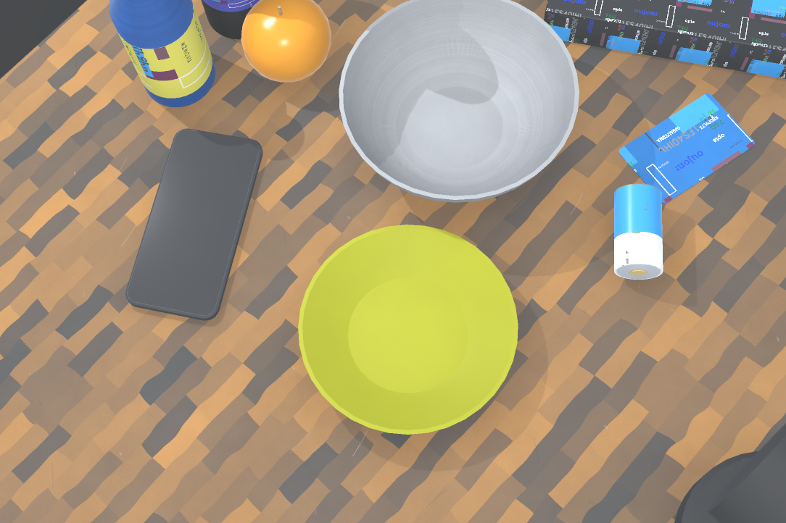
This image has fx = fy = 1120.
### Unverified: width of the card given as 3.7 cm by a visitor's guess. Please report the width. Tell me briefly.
About 5.3 cm across.

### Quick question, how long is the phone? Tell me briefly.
I'd say 14.7 cm.

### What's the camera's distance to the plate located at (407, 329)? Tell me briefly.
It's about 80.2 cm away.

